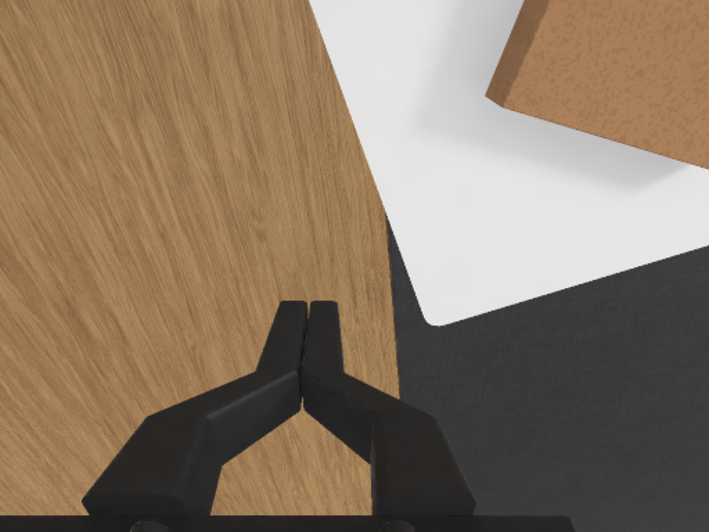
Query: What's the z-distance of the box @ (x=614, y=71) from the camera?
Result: 27.5 centimetres
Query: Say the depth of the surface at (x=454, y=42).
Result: 29.8 centimetres
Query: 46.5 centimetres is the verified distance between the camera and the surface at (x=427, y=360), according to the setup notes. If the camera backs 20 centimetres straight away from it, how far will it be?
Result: 66.5 centimetres
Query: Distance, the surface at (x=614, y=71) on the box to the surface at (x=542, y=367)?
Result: 31.7 centimetres
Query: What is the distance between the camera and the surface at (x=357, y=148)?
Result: 119.6 centimetres
